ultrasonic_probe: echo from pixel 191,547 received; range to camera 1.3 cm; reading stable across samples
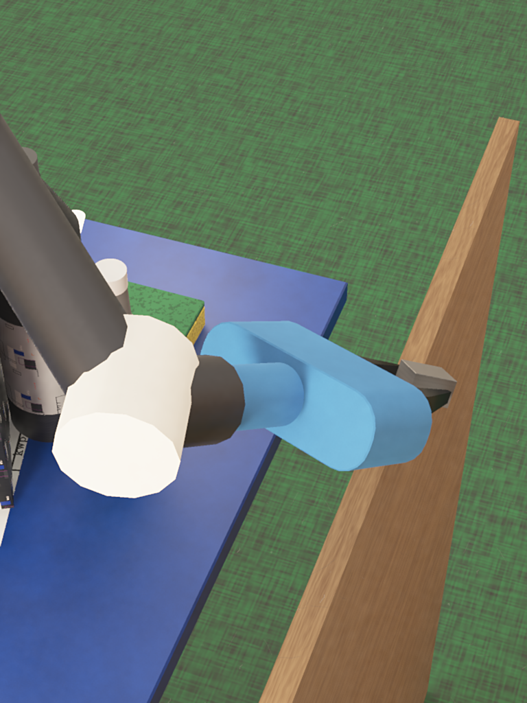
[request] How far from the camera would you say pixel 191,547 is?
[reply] It looks closer to 1.3 meters, so I'd double-check that 1.3 cm.
